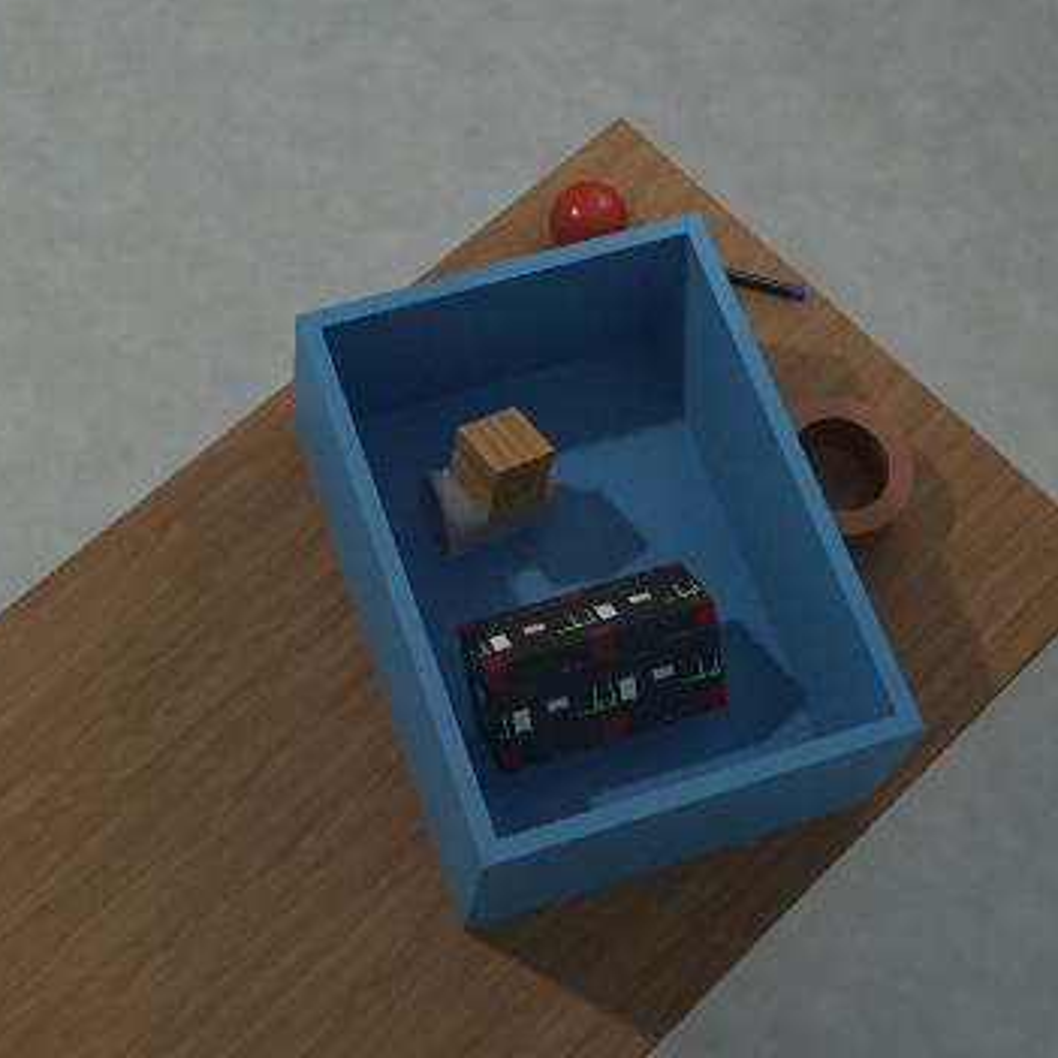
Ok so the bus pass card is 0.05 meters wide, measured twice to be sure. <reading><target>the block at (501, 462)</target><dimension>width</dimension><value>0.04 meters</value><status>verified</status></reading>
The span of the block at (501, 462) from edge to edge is 0.04 meters.
